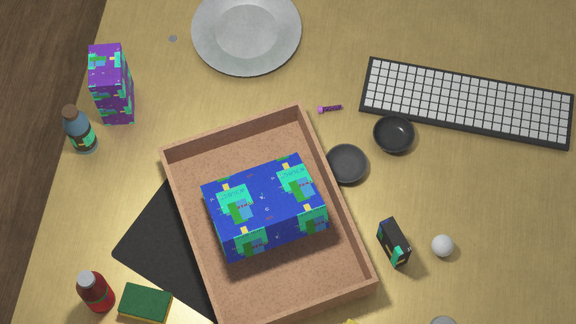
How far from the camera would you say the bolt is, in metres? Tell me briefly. About 1.86 m.
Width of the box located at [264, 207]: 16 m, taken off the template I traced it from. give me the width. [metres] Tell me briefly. I think there's been a mix-up: it looks like 0.2 m, not 16 m.
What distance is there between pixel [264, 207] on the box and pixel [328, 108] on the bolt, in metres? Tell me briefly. The distance is about 0.3 m.
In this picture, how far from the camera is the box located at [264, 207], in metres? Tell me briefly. Depth: 1.66 m.
